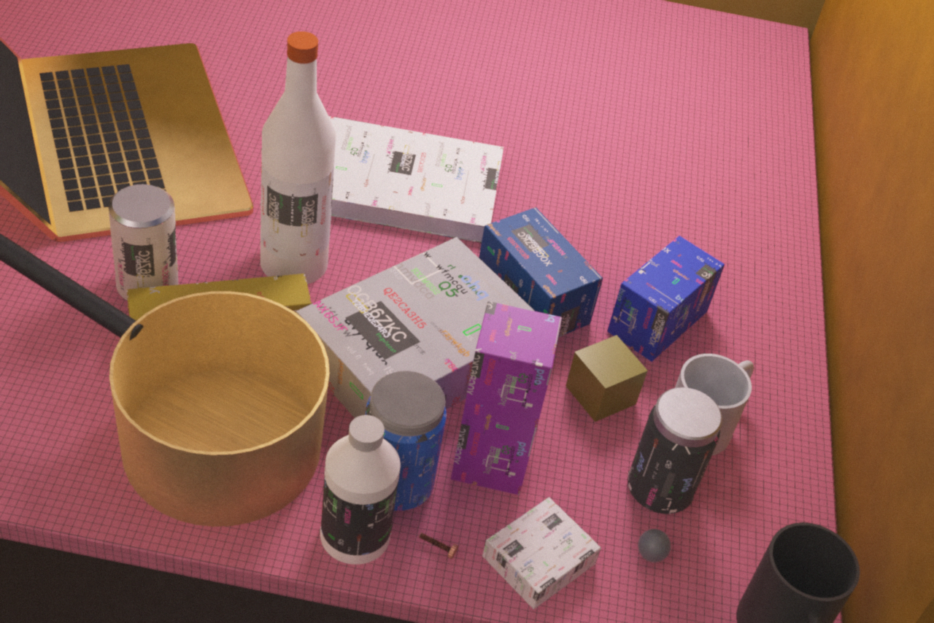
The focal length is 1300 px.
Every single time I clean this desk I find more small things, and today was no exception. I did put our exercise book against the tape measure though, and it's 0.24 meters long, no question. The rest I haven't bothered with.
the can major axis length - 0.11 meters
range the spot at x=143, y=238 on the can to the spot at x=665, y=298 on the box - 0.55 meters
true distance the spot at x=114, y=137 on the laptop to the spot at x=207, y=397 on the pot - 0.42 meters
